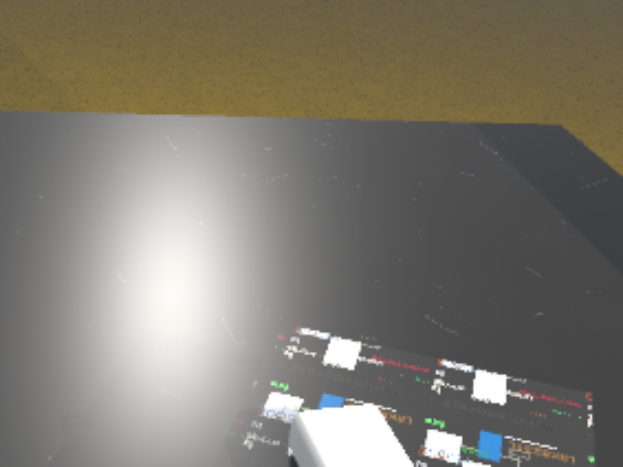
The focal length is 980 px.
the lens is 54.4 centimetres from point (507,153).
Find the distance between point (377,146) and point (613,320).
17.9 centimetres
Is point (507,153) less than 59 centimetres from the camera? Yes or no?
yes
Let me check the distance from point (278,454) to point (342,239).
Straight line: 18.4 centimetres.
